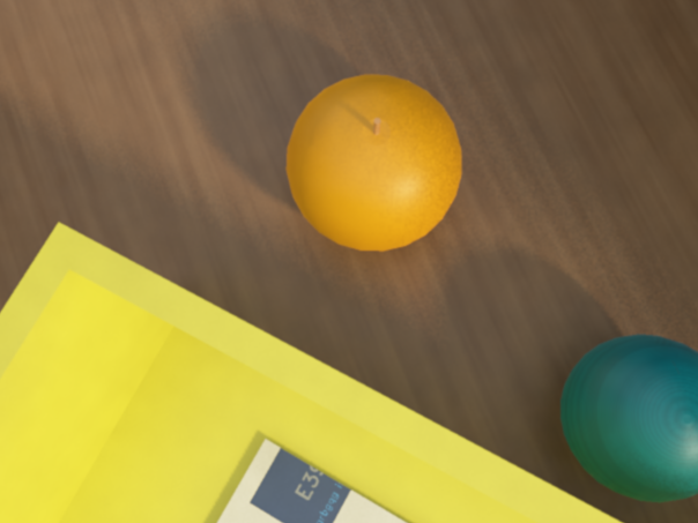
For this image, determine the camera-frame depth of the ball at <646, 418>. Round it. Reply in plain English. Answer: About 0.23 m from the camera.
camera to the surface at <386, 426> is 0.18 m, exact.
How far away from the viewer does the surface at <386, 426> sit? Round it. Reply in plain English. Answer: That's 0.18 m.
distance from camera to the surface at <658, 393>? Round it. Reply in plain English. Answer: The camera is 0.24 m from the surface at <658, 393>.
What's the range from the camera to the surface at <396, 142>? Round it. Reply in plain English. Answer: It's 0.25 m away.
